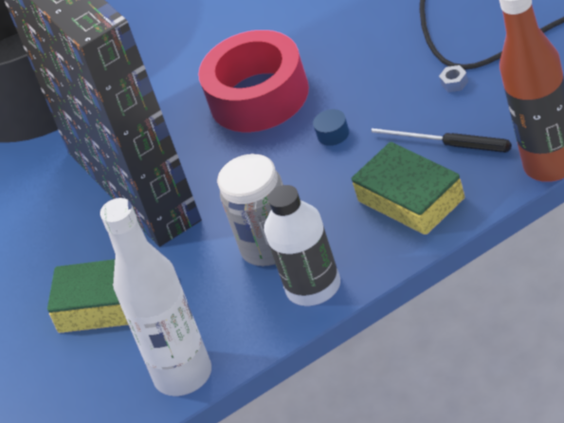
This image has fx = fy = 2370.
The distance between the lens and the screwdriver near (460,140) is 2.5 m.
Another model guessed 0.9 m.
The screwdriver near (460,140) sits 2.5 m from the camera.
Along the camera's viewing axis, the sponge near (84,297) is 2.4 m out.
